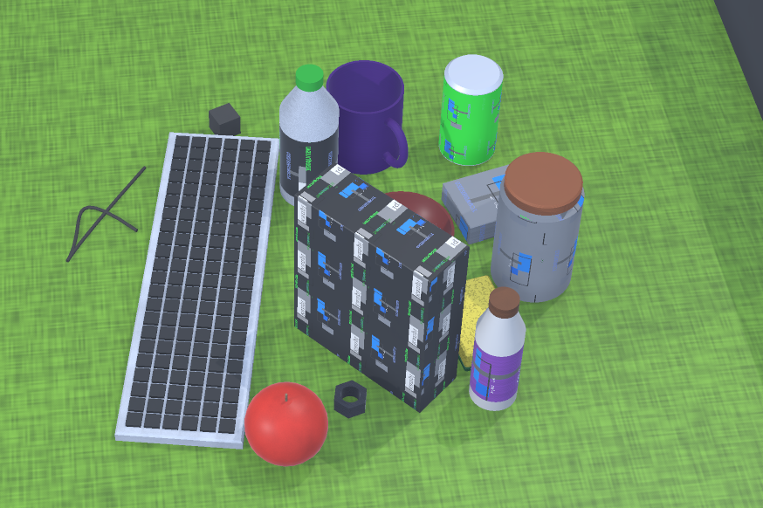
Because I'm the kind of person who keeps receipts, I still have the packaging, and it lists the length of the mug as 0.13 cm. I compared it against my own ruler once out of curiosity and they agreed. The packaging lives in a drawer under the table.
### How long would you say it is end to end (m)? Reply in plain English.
I think there's been a mix-up: it looks like 0.13 m, not 0.13 cm.

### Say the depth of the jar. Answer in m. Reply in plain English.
Roughly 1.93 m.

